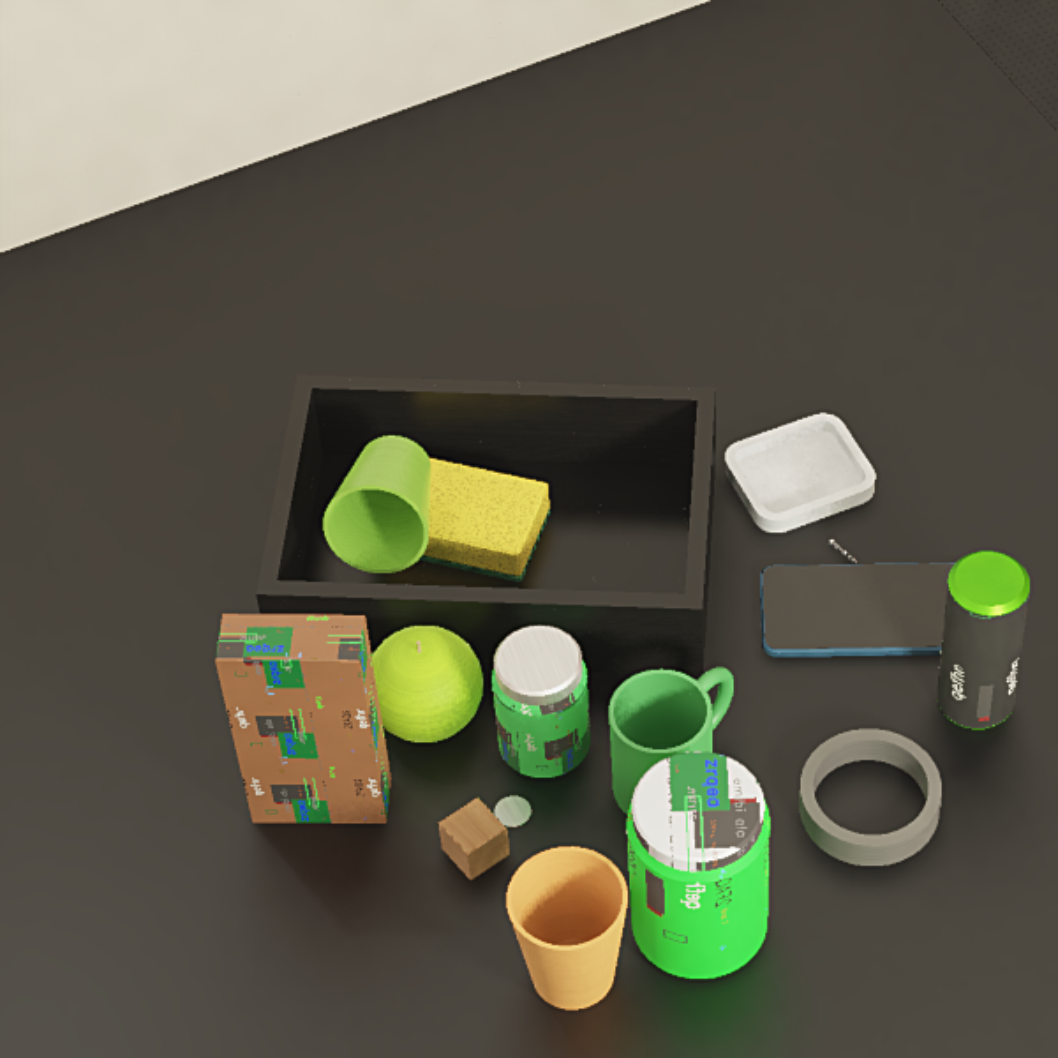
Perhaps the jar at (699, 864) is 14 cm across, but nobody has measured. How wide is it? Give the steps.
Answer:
Depth ≈ 172.1 cm
Endpoints: (630, 864), (767, 864)
Size in the image = 767 − 630 = 137 px
Focal length ≈ 2830 px
Real size = depth × size in the image ÷ focal length = 172.1 × 137 ÷ 2830 = 8.3 cm
